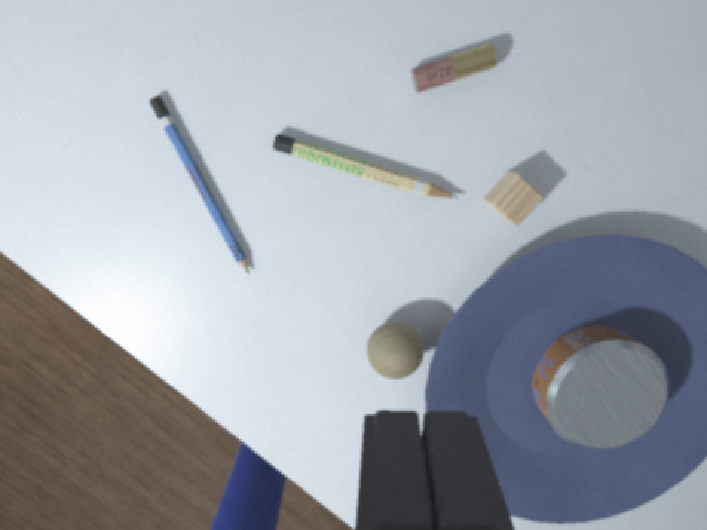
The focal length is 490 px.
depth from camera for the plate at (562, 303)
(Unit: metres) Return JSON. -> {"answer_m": 0.344}
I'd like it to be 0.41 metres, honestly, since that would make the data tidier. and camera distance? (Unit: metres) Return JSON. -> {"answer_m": 0.344}
